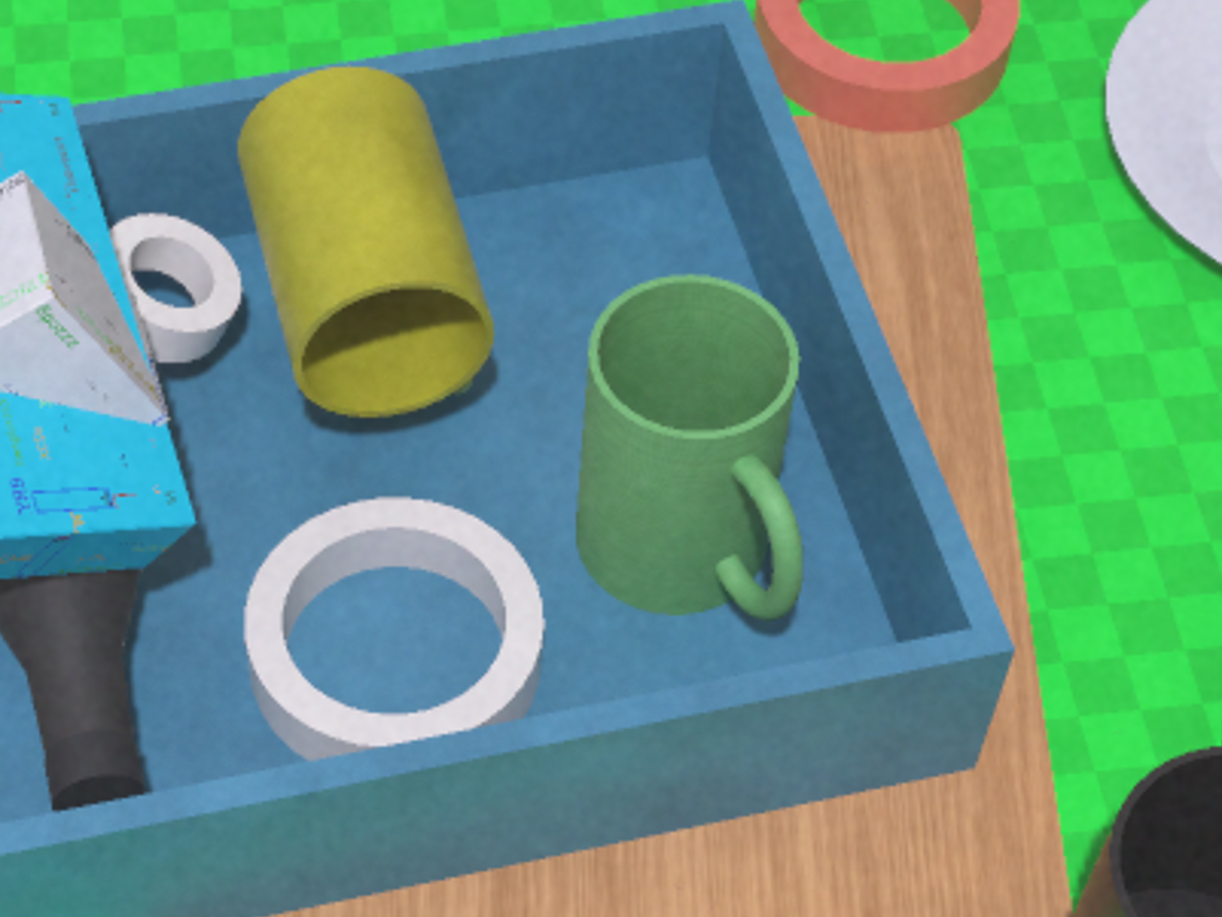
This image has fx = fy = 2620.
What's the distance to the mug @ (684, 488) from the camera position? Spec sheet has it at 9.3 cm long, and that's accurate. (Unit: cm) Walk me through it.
Real size ≈ 9.3 cm (as stated)
Edge pixels: (690, 275), (690, 613)
Size in pixels = 613 - 275 = 338 px
Depth = focal length · real size / size in pixels = 2620 · 9.3 / 338 = 72.1 cm
